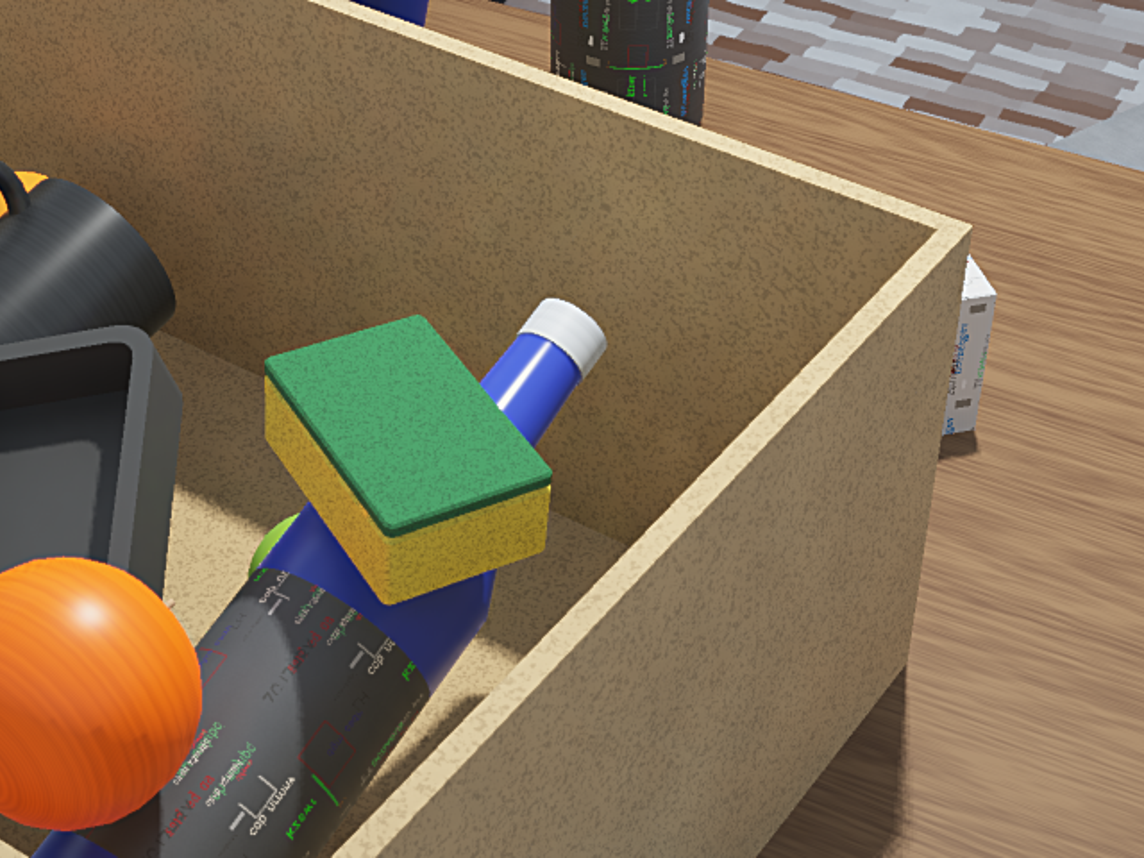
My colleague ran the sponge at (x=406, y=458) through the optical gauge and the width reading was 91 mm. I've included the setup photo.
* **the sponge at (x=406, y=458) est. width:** 91 mm.
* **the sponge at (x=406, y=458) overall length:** 132 mm.
